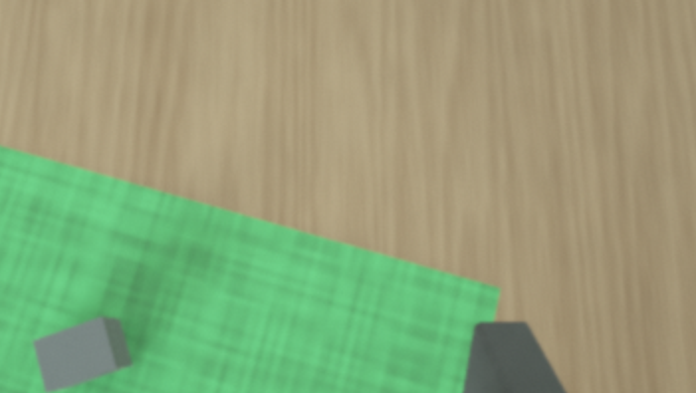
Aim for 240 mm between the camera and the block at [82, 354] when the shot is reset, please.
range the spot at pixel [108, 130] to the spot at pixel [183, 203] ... 50 mm
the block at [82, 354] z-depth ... 283 mm
